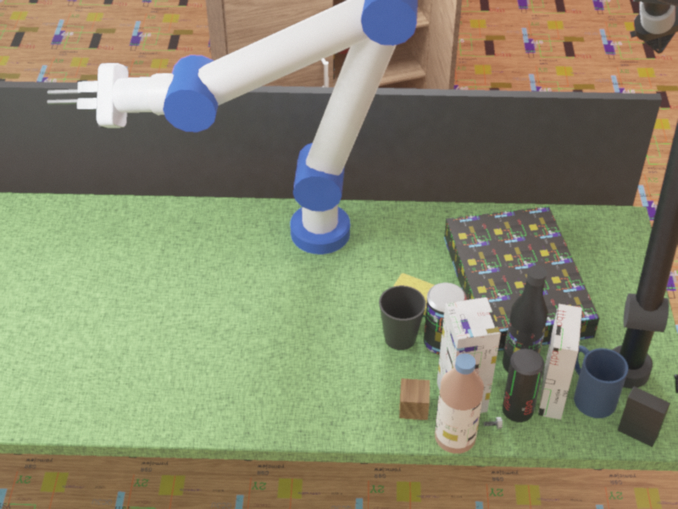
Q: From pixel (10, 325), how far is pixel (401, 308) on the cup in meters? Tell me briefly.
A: Roughly 0.7 m in a straight line.
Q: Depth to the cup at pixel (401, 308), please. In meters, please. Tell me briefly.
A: Maybe 1.88 m.
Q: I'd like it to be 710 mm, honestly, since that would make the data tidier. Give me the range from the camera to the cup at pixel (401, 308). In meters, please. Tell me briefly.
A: Estimated at 1.88 m.
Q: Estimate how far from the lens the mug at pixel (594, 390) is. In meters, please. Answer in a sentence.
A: I'd estimate 1.72 m.
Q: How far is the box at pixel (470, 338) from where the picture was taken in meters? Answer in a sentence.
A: The box at pixel (470, 338) sits about 1.63 m away.
